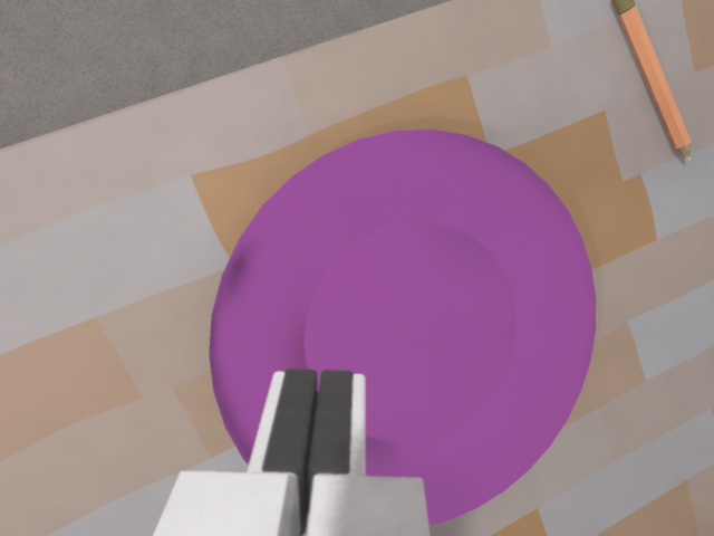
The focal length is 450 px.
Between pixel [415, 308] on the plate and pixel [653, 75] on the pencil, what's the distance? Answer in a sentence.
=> That's roughly 21.5 centimeters.
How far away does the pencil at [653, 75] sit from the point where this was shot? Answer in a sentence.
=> It's roughly 28.8 centimeters from the lens.
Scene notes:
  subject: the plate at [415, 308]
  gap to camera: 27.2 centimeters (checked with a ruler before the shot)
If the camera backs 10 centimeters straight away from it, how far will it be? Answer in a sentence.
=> It works out to 37.2 centimeters.
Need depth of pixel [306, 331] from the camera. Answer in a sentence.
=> That's 25.7 centimeters.
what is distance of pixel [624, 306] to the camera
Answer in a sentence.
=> The camera is 31.7 centimeters from pixel [624, 306].
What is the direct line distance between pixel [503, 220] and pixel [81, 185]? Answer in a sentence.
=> It comes to 23.2 centimeters.
